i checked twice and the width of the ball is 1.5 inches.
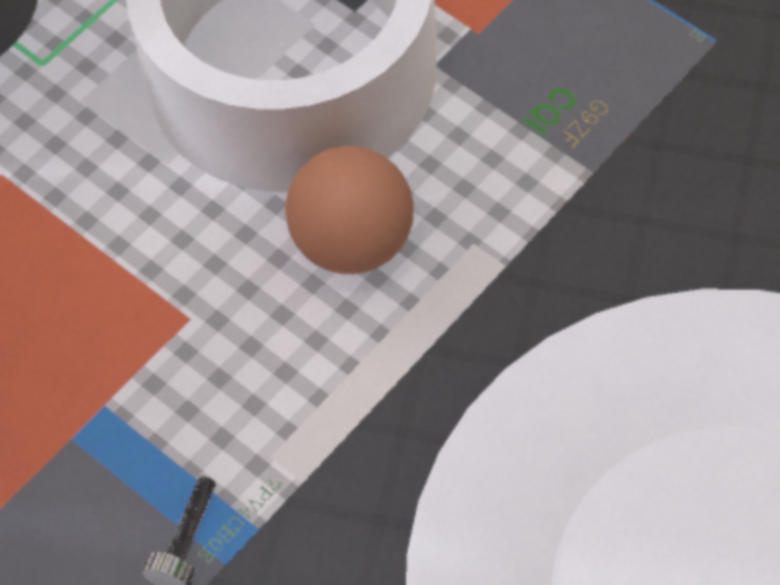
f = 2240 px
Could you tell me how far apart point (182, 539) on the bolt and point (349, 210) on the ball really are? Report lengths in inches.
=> 4.3 inches
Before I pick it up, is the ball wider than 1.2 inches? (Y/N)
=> Y
